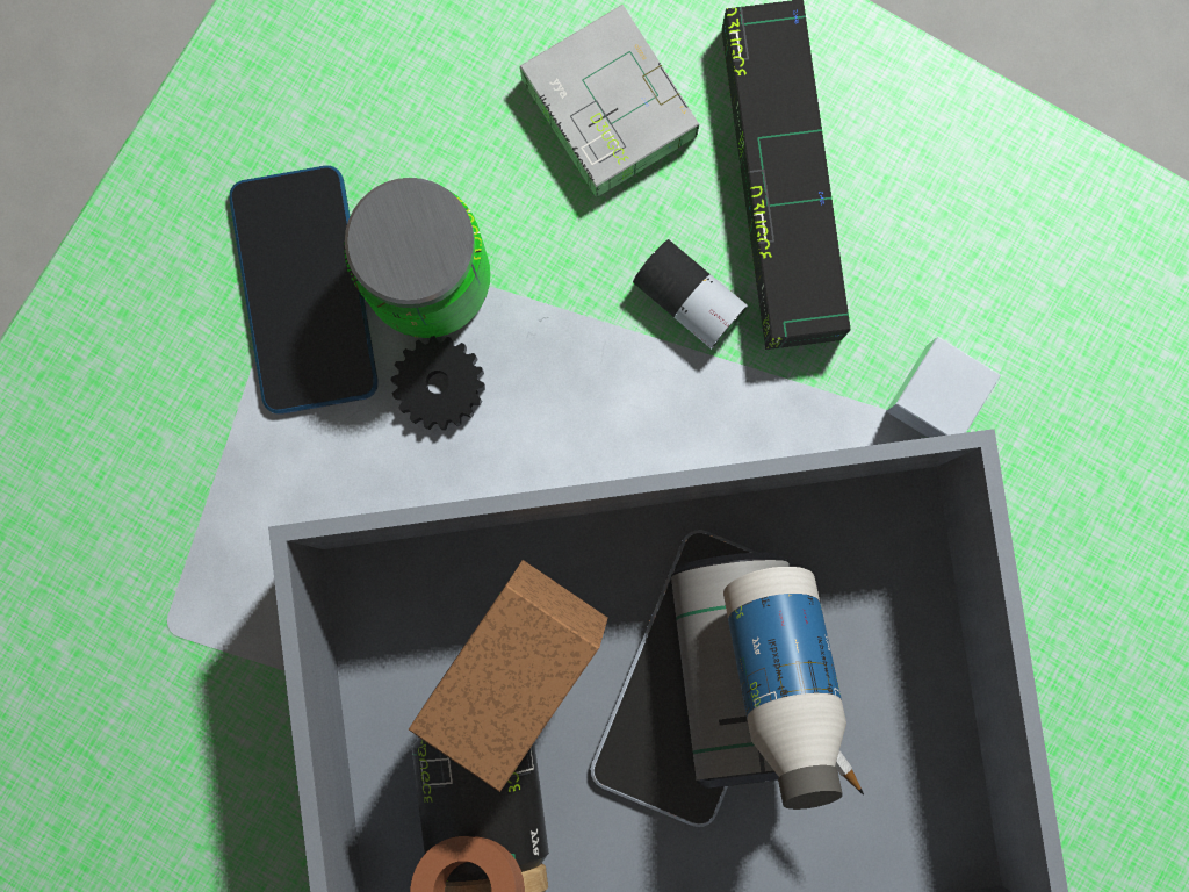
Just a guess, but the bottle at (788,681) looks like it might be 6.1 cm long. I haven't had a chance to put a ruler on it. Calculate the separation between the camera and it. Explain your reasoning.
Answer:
Physical size ≈ 12.0 cm
Endpoints: (766, 570), (813, 806)
Size in the image = √((813 − 766)² + (806 − 570)²) = 241 px
Focal length ≈ 1700 px
Depth = focal length × physical size ÷ size in the image = 1700 × 12.0 ÷ 241 = 84.6 cm
